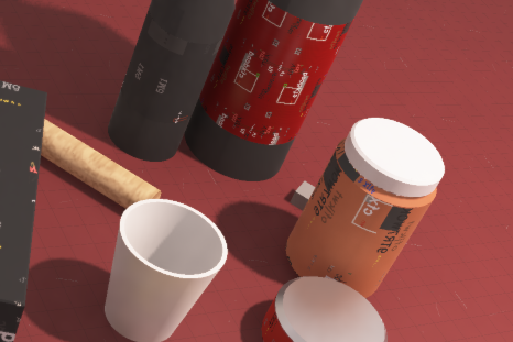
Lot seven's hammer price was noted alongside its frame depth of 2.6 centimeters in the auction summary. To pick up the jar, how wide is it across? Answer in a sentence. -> In reality, the jar is 7.7 centimeters wide.
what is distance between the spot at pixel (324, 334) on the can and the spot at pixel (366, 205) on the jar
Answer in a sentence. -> Measured point to point, the spot at pixel (324, 334) on the can and the spot at pixel (366, 205) on the jar are 9.8 centimeters apart.
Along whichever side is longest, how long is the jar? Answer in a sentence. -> The overall length of the jar works out to 12.5 centimeters.
